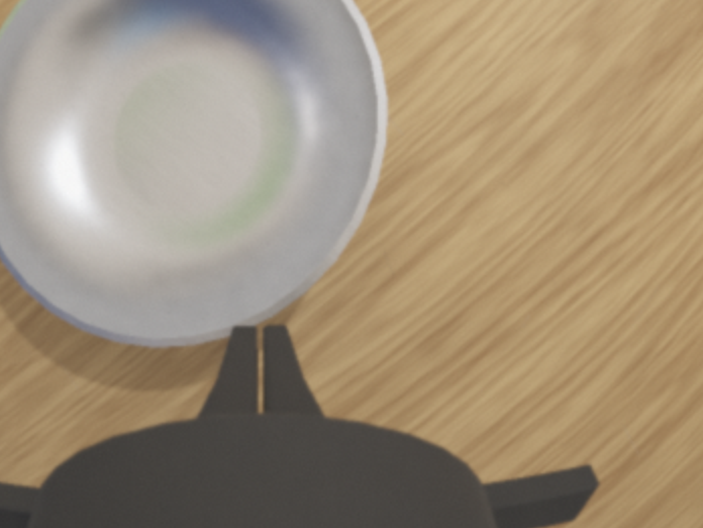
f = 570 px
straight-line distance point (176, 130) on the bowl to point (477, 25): 14 centimetres.
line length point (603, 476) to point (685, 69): 19 centimetres.
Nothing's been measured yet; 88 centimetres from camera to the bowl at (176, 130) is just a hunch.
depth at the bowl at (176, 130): 23 centimetres.
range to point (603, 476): 24 centimetres.
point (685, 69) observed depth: 23 centimetres.
